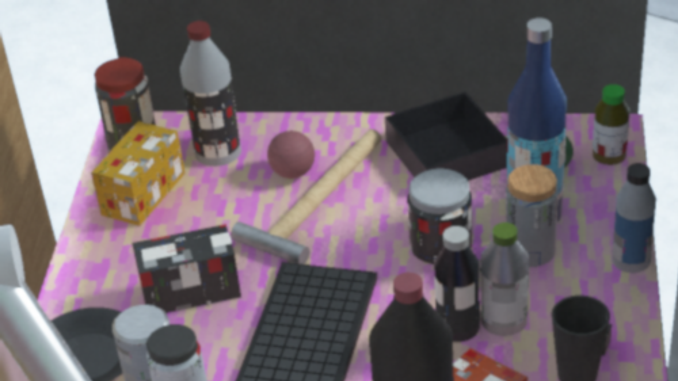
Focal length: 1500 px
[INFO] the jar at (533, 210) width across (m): 0.06
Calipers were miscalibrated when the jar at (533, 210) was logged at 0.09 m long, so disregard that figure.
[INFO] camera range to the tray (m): 2.19
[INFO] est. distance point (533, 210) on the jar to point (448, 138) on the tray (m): 0.32
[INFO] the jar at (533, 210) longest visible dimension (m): 0.14
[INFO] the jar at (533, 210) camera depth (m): 1.91
